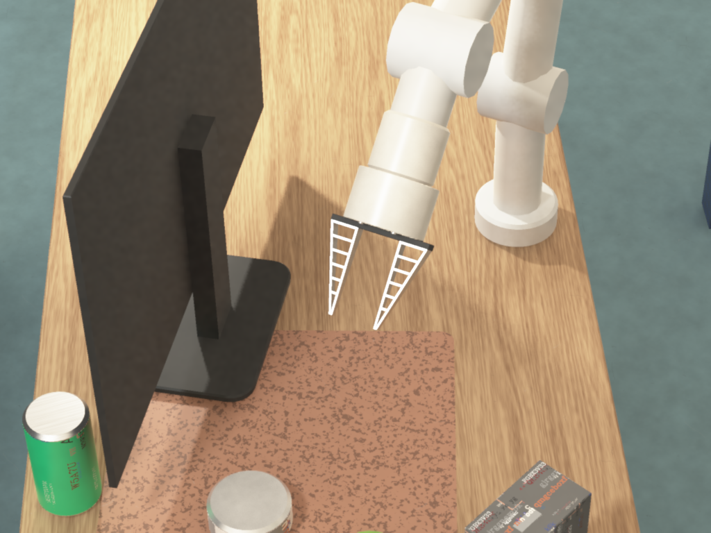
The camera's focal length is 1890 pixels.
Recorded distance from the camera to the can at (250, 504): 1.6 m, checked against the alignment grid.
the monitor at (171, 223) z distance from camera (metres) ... 1.64
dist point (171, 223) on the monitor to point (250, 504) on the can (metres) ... 0.25
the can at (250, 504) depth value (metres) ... 1.6
